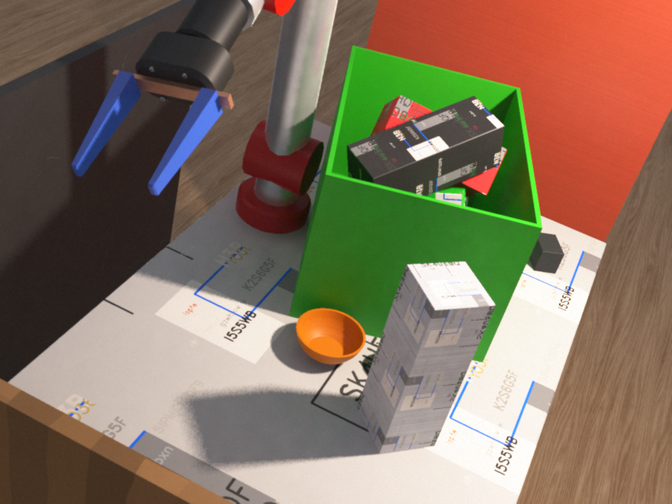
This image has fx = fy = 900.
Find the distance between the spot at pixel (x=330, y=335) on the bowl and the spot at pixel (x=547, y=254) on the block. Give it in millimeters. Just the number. 402
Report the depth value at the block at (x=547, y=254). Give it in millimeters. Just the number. 1354
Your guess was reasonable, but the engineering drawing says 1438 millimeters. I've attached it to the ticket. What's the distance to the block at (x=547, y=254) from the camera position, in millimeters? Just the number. 1438
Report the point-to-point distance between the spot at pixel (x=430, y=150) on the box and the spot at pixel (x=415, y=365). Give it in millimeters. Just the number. 312
